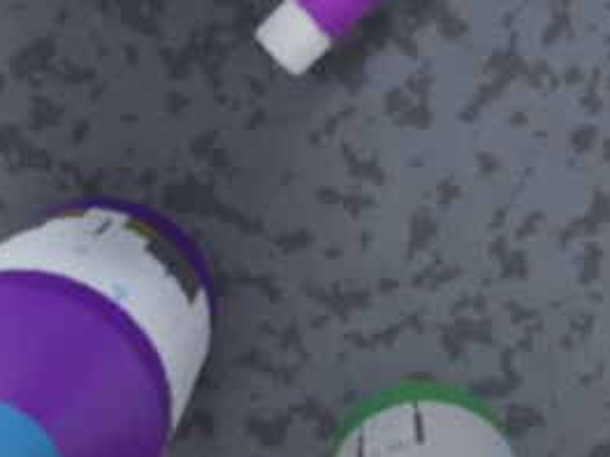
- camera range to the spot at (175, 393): 0.217 meters.
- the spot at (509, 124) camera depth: 0.268 meters.
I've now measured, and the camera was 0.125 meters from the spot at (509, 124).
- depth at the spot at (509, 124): 0.125 meters.
